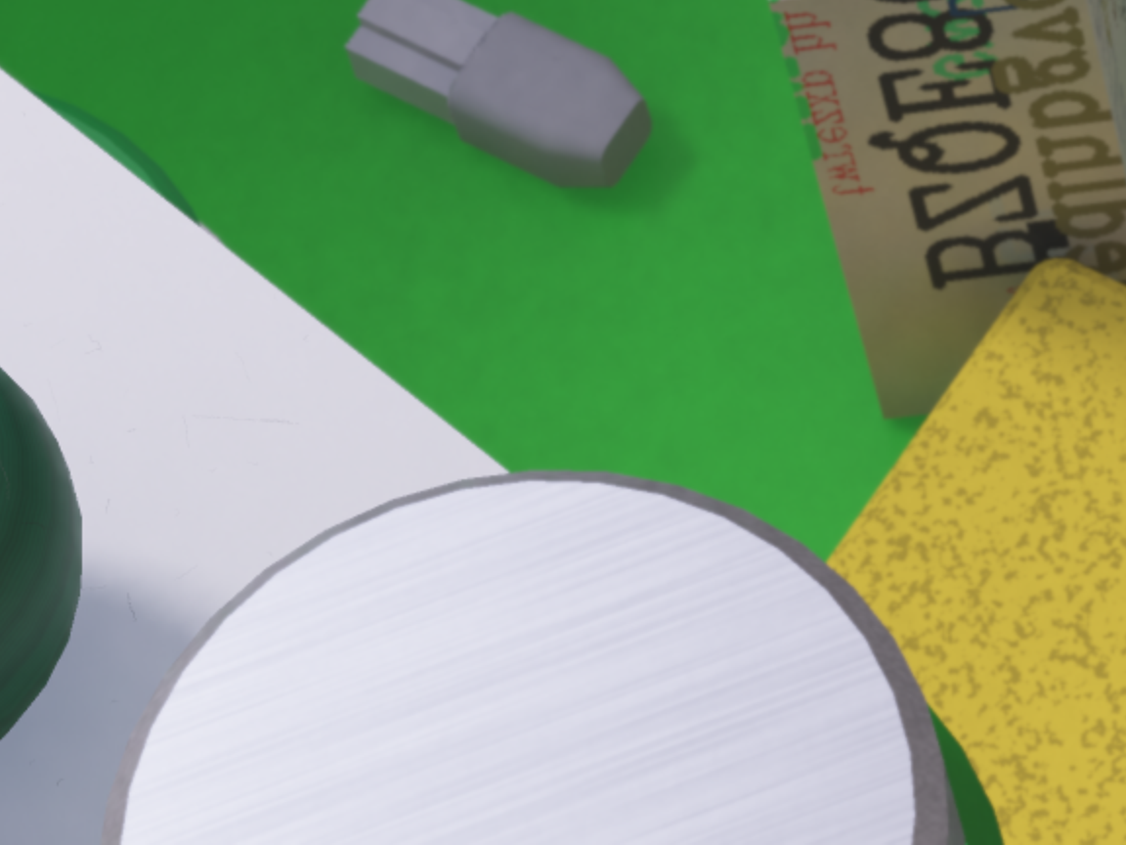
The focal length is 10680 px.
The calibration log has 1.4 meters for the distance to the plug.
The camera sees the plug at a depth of 1.4 meters.
